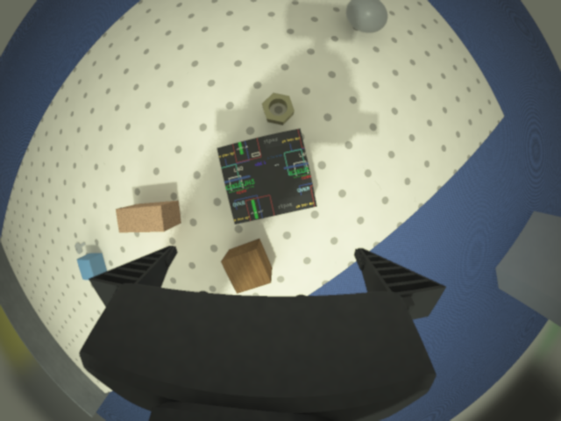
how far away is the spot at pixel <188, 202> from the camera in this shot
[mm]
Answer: 314 mm.
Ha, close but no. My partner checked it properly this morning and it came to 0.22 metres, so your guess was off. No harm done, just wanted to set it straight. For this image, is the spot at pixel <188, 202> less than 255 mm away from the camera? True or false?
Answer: True.
